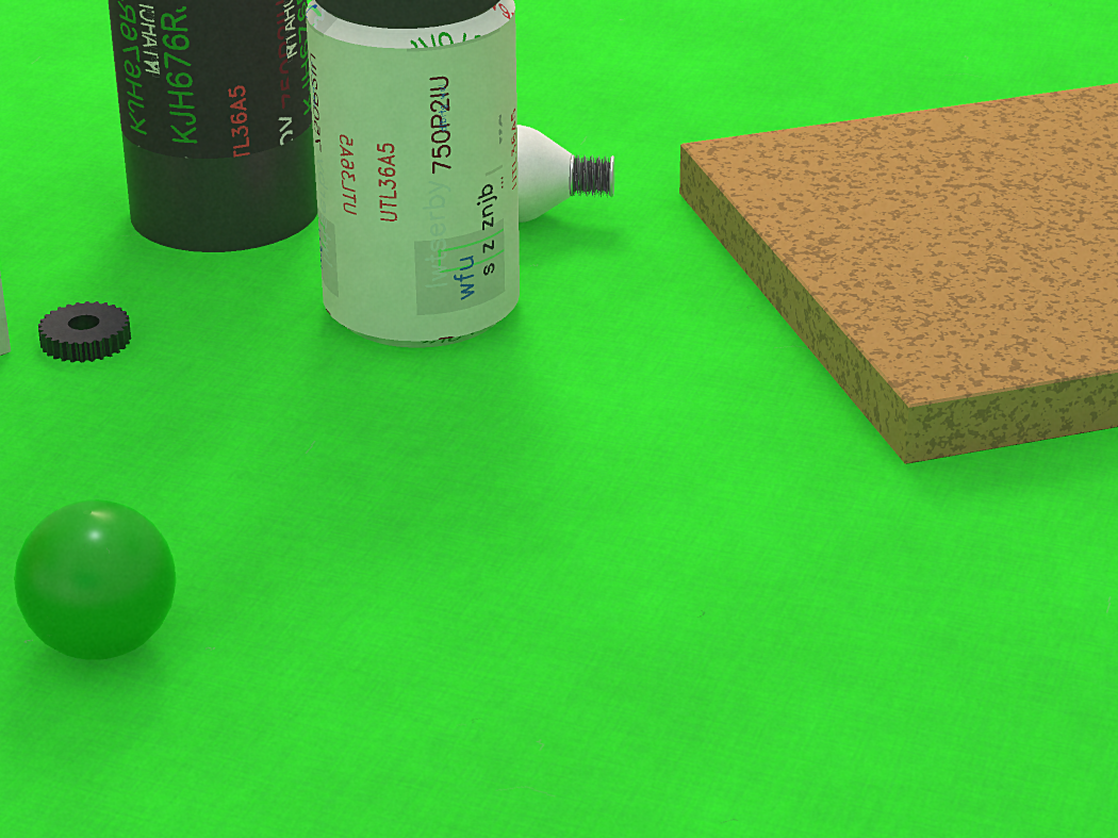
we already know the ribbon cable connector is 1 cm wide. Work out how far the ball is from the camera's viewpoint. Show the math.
Actual span ≈ 4.6 cm
Edges: (38, 523), (151, 635)
Apparent span = √((151 - 38)² + (635 - 523)²) = 159 px
Focal length ≈ 2500 px
Depth = focal length × actual span / apparent span = 2500 × 4.6 / 159 = 72.3 cm
